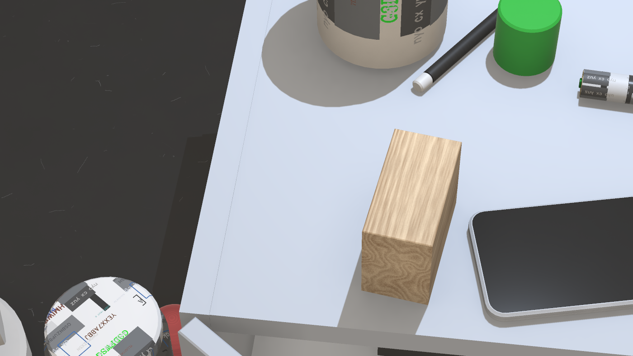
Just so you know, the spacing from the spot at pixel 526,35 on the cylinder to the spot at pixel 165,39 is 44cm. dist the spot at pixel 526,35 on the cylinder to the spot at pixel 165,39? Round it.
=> 44cm.
